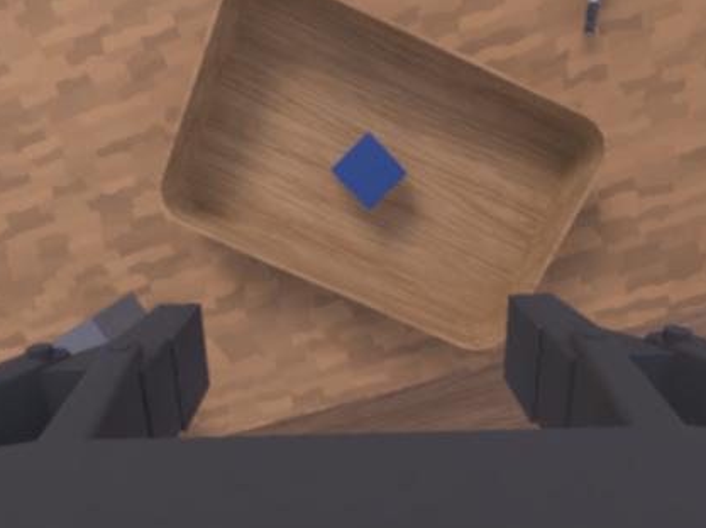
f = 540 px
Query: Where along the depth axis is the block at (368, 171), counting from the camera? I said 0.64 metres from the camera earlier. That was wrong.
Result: The block at (368, 171) sits about 0.377 metres away.
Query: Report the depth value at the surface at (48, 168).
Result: About 0.42 metres from the camera.
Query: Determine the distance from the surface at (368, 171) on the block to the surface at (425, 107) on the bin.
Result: About 0.069 metres, straight-line.
